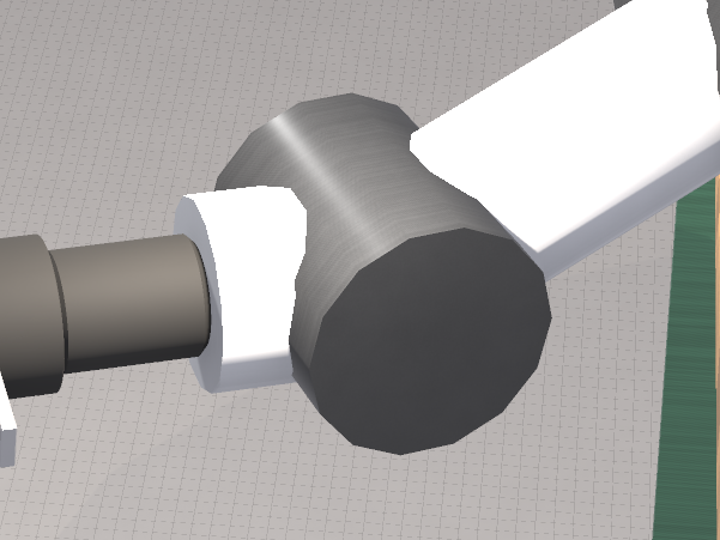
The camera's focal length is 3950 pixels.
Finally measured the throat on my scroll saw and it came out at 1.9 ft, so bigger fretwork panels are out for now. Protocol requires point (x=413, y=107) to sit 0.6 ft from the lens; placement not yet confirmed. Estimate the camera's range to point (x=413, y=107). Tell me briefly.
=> Maybe 12.4 ft.
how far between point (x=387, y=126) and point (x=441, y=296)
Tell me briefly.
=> ~0.3 ft
